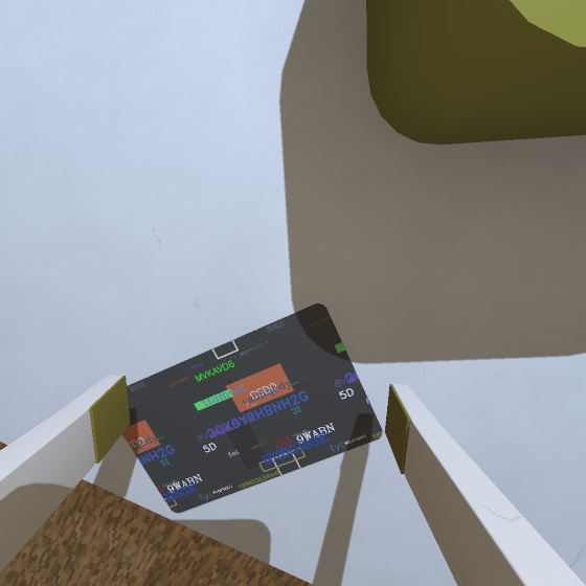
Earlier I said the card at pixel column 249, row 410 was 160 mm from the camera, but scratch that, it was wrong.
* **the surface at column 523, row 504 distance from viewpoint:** 126 mm
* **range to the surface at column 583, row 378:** 114 mm
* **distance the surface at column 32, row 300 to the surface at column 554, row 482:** 192 mm
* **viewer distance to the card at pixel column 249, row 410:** 120 mm
